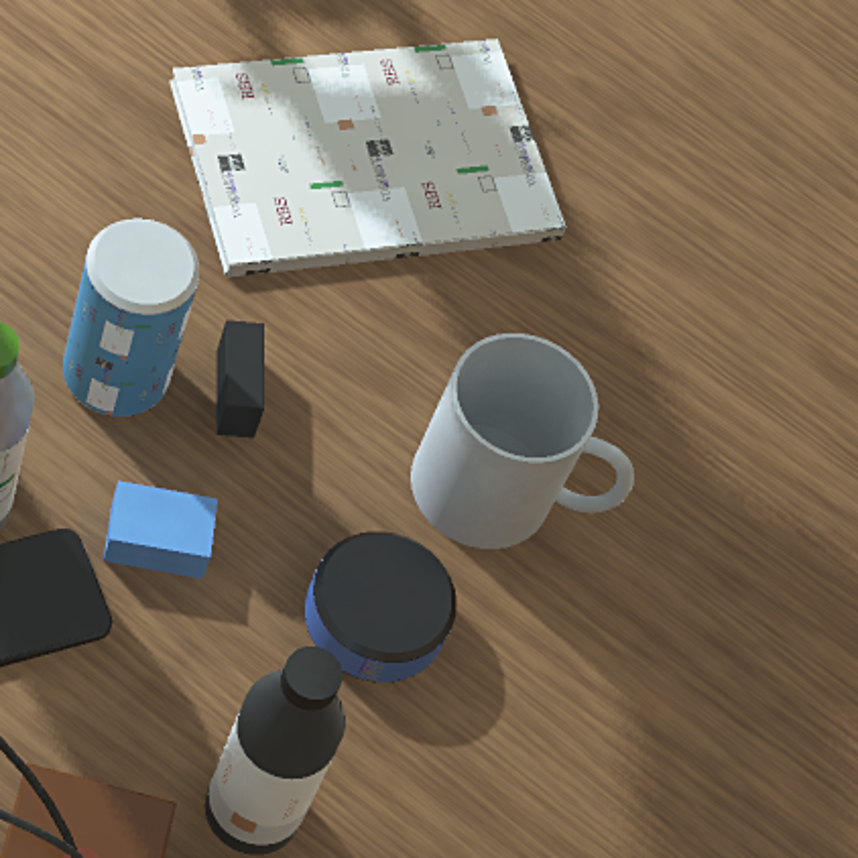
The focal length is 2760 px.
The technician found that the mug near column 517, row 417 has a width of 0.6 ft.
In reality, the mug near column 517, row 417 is 0.6 ft wide.
